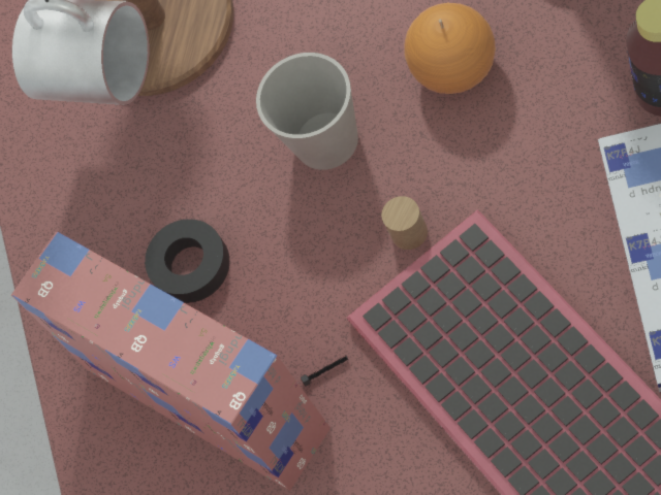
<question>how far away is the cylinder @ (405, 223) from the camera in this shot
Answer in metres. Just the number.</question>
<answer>1.37</answer>
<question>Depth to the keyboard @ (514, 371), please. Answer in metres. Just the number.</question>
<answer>1.33</answer>
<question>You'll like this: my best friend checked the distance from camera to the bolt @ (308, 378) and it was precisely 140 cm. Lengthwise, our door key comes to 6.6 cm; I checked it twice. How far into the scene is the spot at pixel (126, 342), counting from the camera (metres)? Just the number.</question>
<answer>1.27</answer>
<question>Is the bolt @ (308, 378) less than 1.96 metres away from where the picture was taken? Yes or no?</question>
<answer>Yes.</answer>
